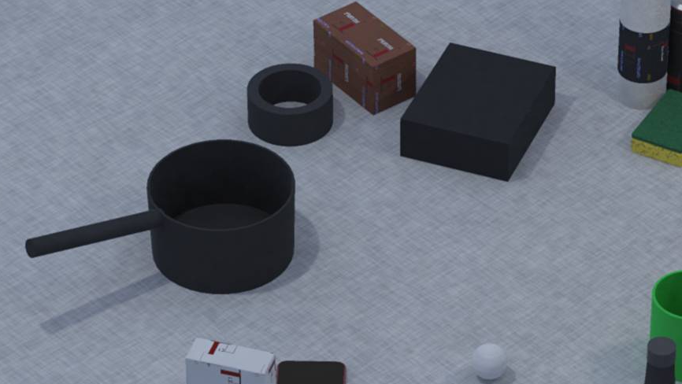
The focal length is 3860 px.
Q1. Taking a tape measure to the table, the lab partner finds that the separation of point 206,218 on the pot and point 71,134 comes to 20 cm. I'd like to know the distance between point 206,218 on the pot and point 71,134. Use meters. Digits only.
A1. 0.2

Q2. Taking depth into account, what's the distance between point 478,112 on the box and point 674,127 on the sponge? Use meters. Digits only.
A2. 0.2

